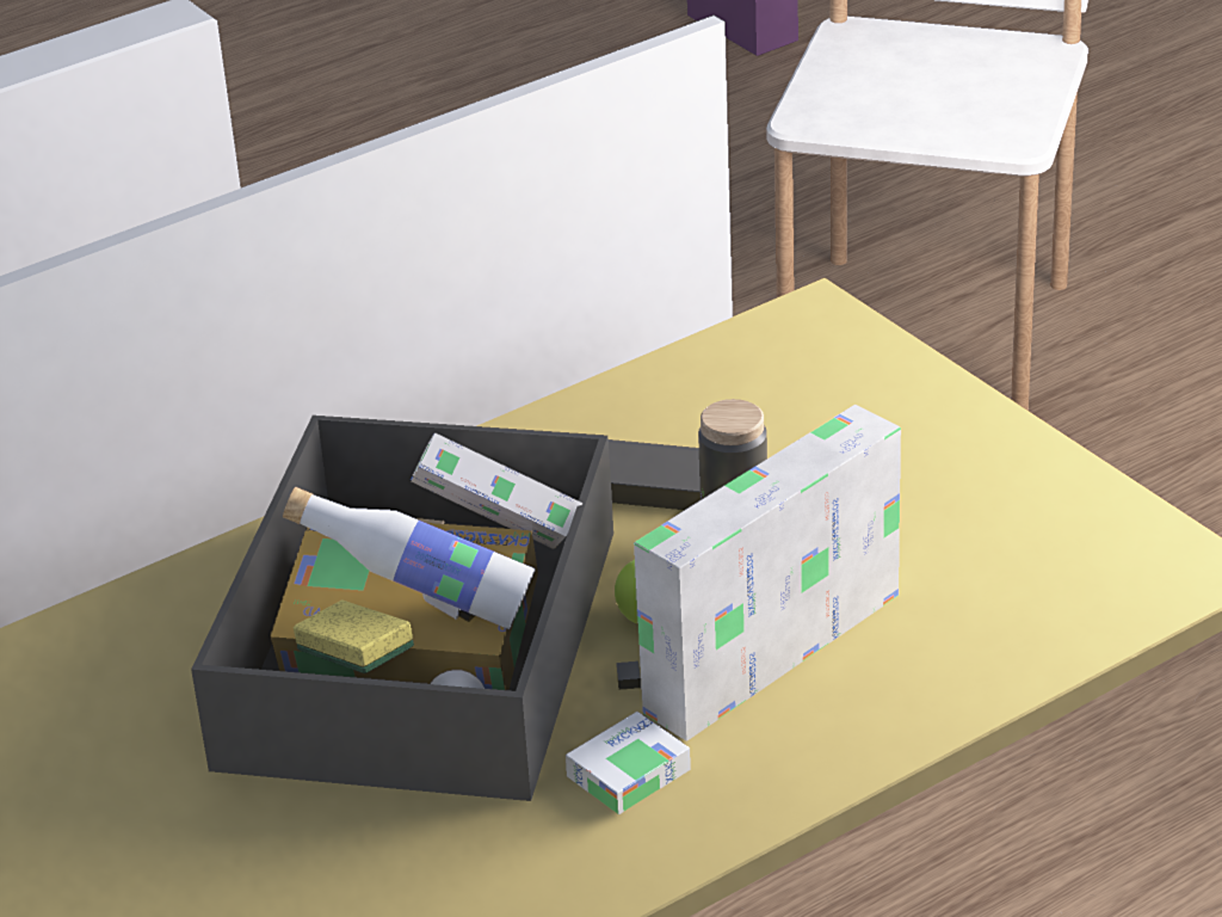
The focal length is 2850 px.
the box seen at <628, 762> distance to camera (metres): 2.5
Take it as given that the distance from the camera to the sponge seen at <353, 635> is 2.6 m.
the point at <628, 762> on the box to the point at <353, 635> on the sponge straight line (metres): 0.3
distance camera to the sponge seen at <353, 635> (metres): 2.6
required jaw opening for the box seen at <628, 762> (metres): 0.1
